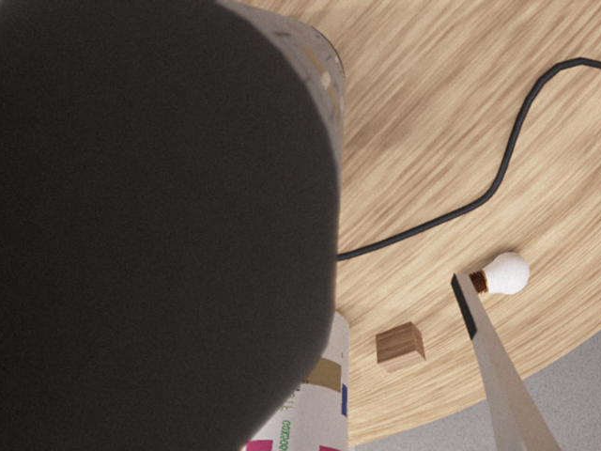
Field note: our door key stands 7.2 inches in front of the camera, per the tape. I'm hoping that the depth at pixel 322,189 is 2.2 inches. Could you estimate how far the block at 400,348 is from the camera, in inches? 8.6
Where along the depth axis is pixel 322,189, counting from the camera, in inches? 1.1
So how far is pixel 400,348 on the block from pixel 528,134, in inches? 7.1
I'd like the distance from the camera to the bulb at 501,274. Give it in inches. 6.5
